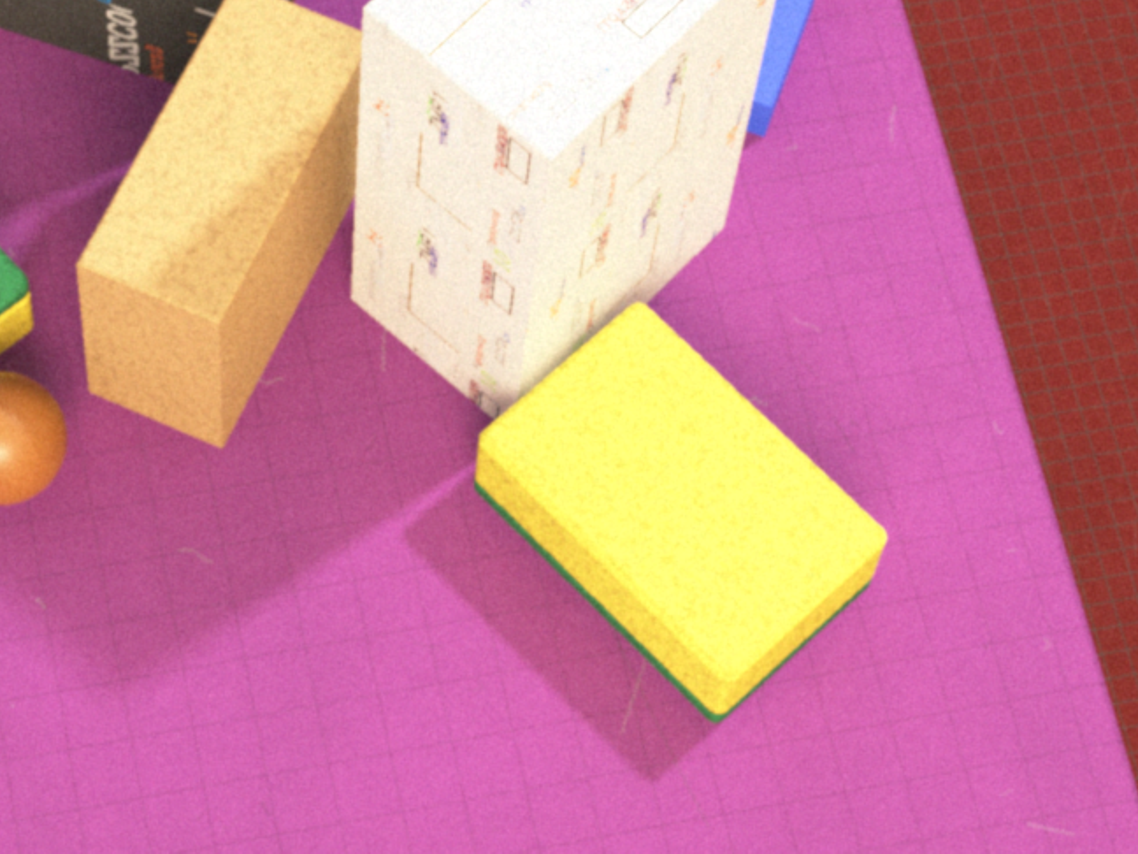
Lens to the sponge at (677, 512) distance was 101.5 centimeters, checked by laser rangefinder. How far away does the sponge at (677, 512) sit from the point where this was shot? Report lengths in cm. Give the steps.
Distance = 101.5 cm (as stated)
There's nothing to calculate: the depth is 101.5 cm.
